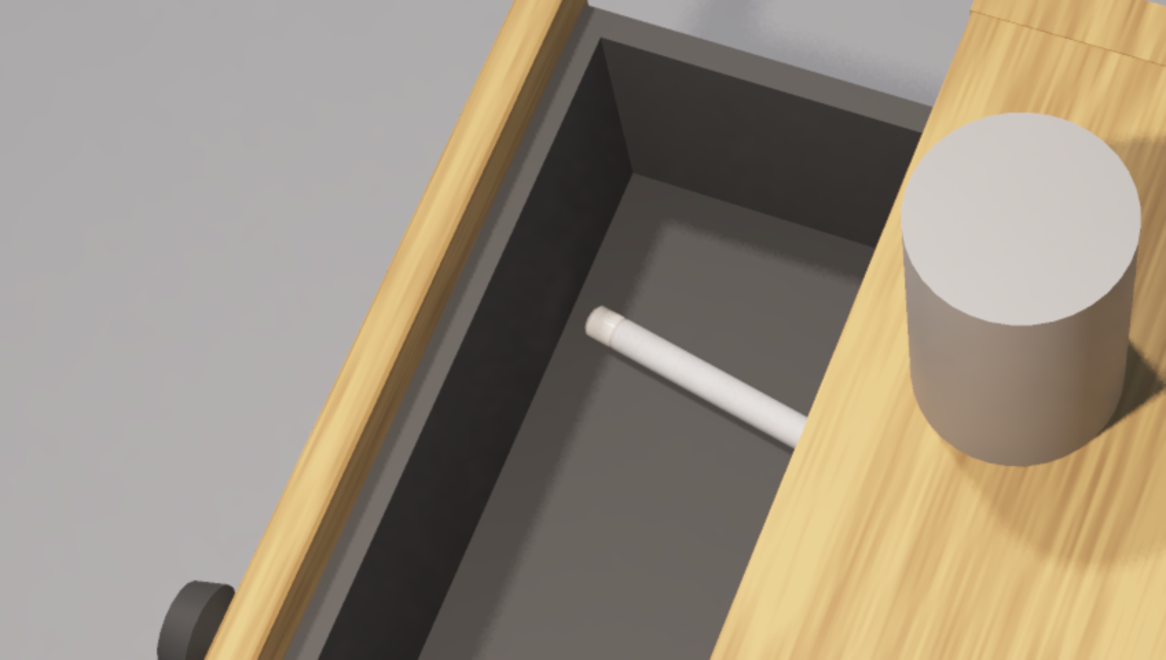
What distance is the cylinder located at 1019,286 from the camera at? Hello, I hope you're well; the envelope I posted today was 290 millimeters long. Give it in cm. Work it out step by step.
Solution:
True span ≈ 4.8 cm
Endpoints: (905, 289), (1133, 289)
Apparent span = 1133 - 905 = 228 px
Focal length ≈ 2920 px
Depth = focal length * true span / apparent span = 2920 * 4.8 / 228 = 61.5 cm
